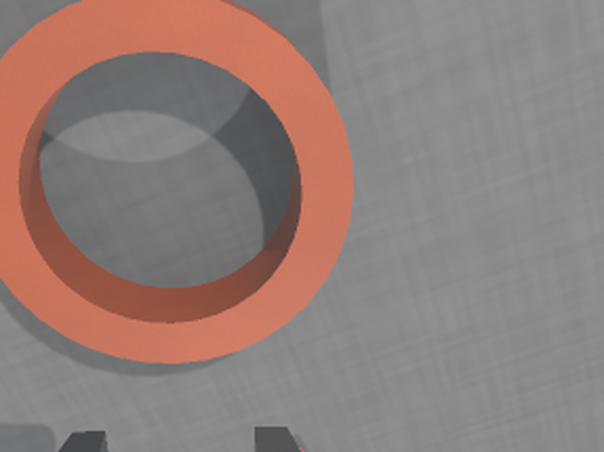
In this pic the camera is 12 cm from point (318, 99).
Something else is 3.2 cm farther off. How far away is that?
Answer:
15.2 cm
